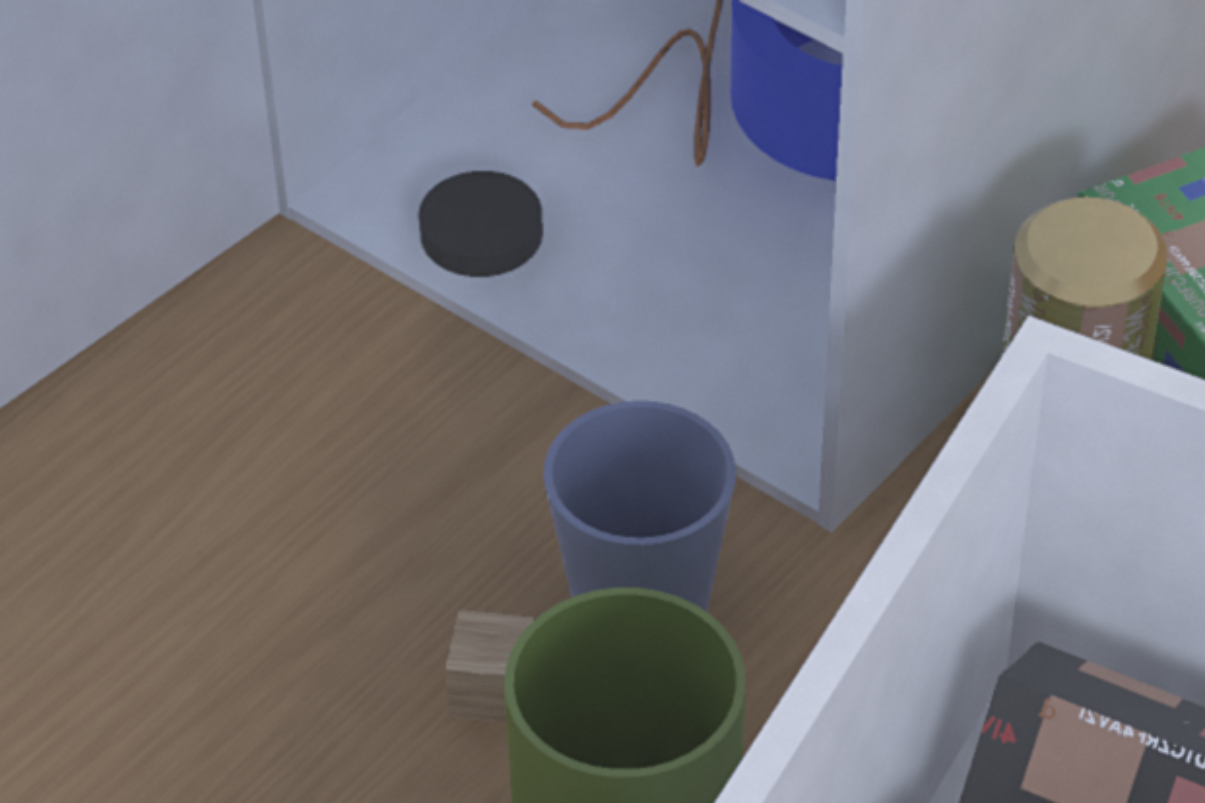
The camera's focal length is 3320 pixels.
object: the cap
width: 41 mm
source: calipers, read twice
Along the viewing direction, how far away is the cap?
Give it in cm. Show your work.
Physical size ~ 4.1 cm, as given
Endpoints: (420, 224), (542, 224)
Size in the image = 542 - 420 = 122 px
Distance = focal length * physical size / size in the image = 3320 * 4.1 / 122 = 111.6 cm
